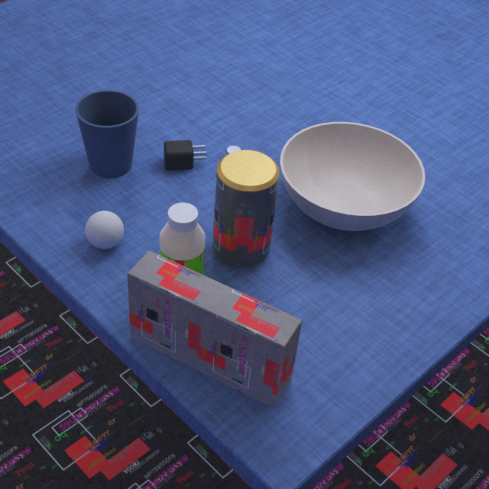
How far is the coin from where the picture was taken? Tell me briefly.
Looks like 107.3 cm.
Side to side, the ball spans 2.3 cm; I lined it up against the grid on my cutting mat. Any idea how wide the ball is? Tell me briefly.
2.3 cm
